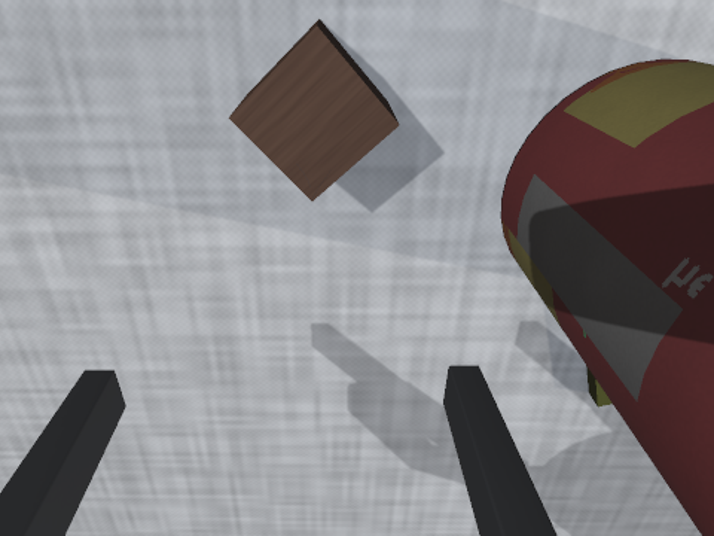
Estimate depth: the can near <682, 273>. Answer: 7.8 cm
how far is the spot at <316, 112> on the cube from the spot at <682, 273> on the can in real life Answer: 7.7 cm
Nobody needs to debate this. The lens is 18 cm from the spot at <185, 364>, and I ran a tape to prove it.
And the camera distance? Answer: 18 cm
